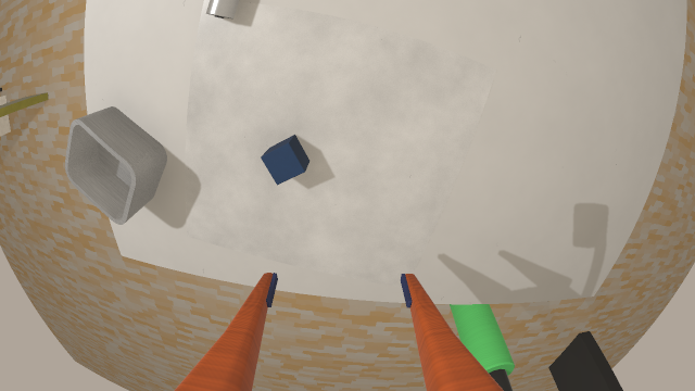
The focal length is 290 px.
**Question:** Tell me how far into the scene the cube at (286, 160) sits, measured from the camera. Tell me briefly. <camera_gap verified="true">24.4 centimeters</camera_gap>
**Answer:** 24.4 centimeters from the camera.

